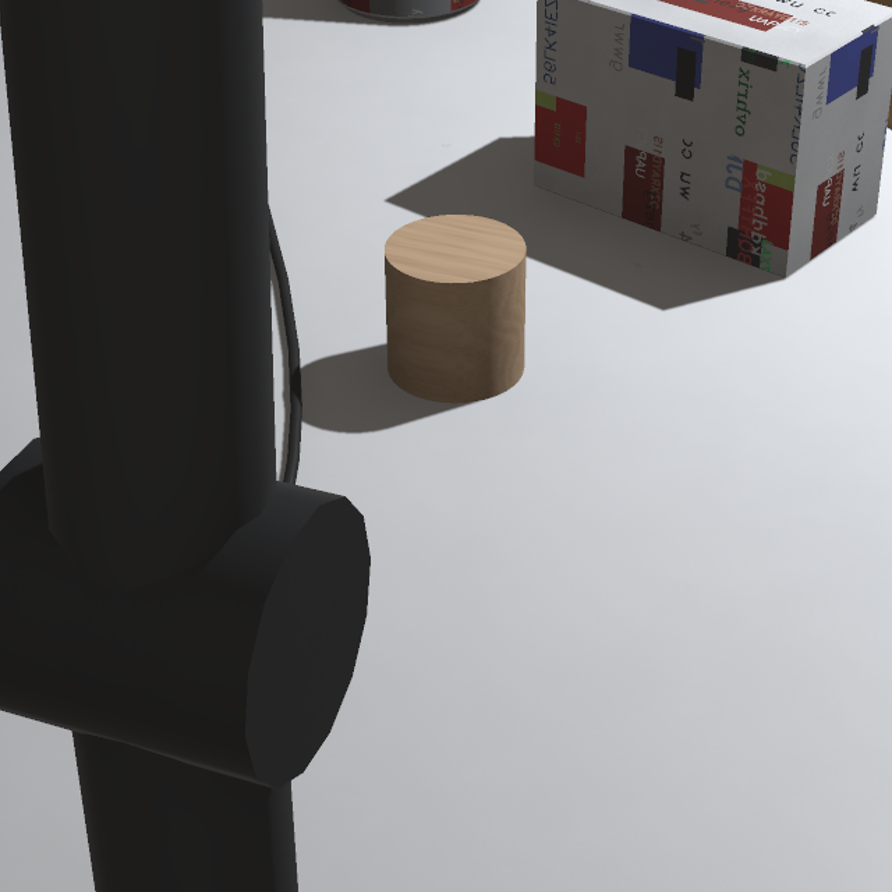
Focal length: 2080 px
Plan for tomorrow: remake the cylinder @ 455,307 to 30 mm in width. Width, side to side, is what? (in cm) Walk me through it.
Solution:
Distance ~ 69.2 cm
Opposite edges: (386, 308), (524, 308)
Apparent size = 524 - 386 = 138 px
Actual size = distance * apparent size / focal length = 69.2 * 138 / 2080 = 4.6 cm
